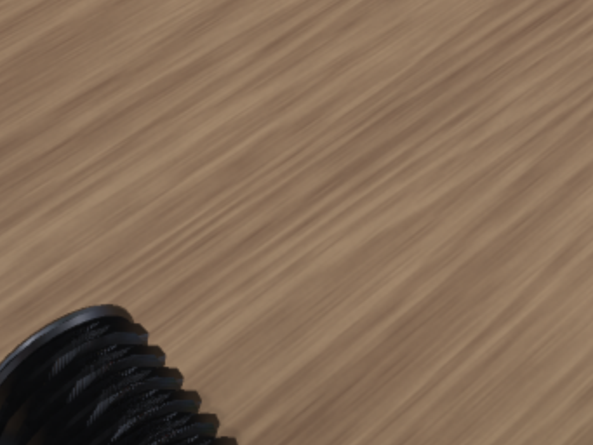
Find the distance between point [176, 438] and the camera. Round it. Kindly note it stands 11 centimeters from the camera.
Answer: 11 centimeters
